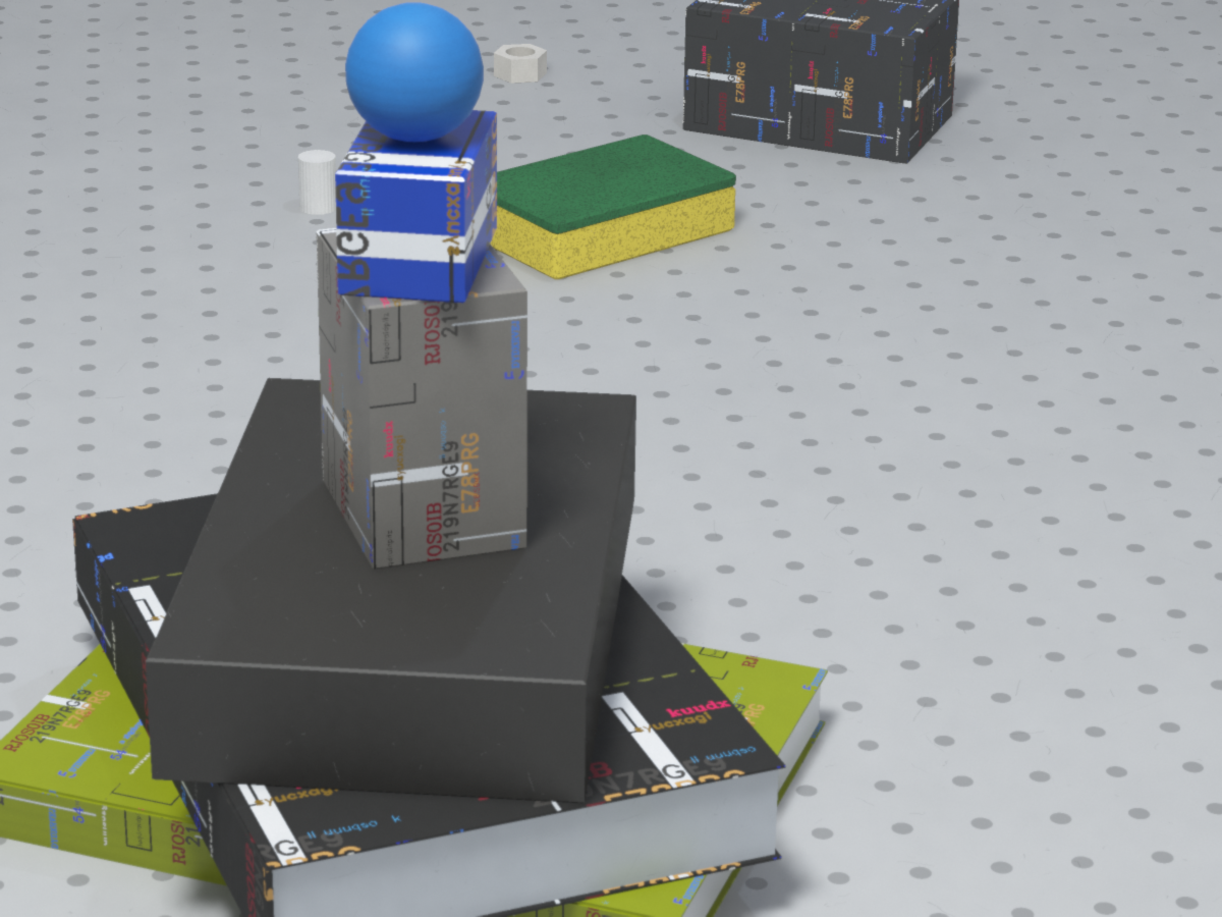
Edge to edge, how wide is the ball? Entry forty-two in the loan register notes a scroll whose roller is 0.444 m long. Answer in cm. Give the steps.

Distance from the camera ≈ 98.6 cm
Opposite edges: (365, 23), (462, 121)
Size in pixels = √((462 - 365)² + (121 - 23)²) = 138 px
Focal length ≈ 3220 px
Real size = distance from the camera · size in pixels / focal length = 98.6 · 138 / 3220 = 4.2 cm
